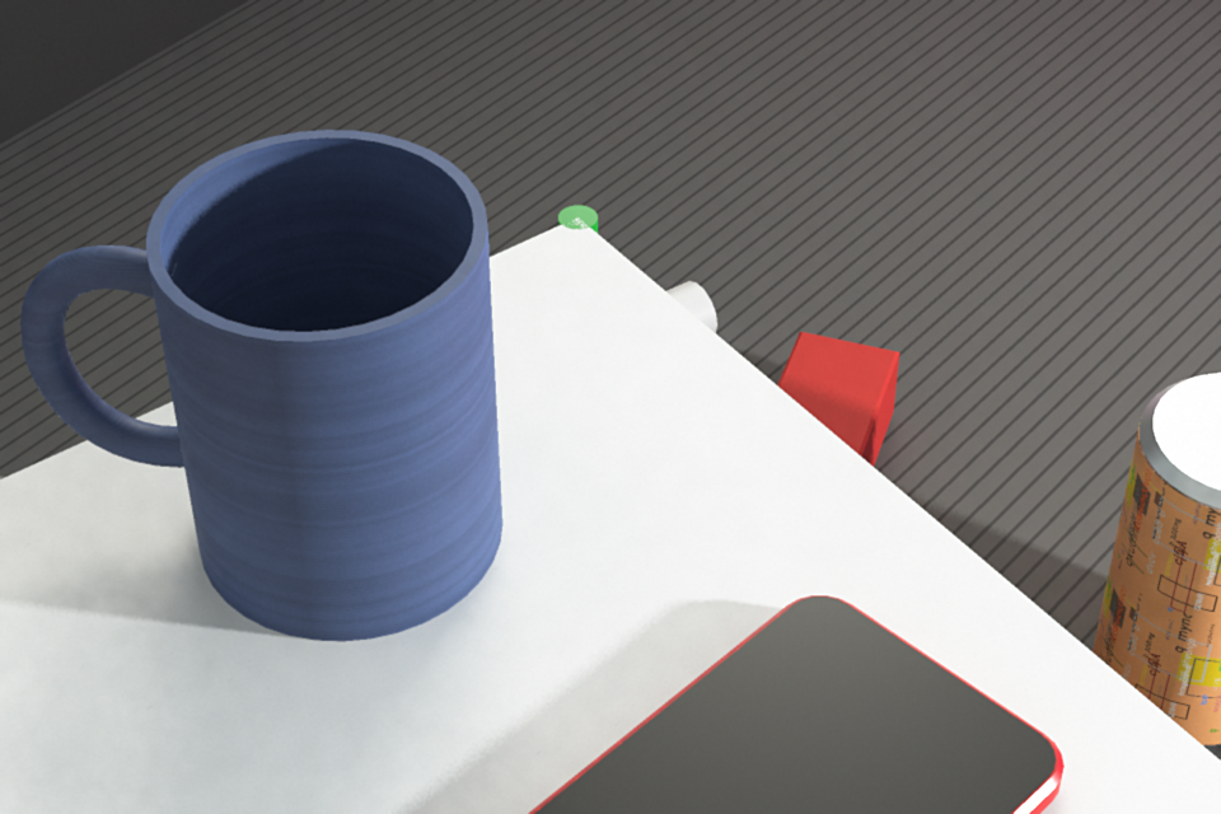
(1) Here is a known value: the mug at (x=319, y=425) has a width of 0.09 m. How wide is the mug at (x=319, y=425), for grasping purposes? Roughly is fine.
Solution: 0.09 m.
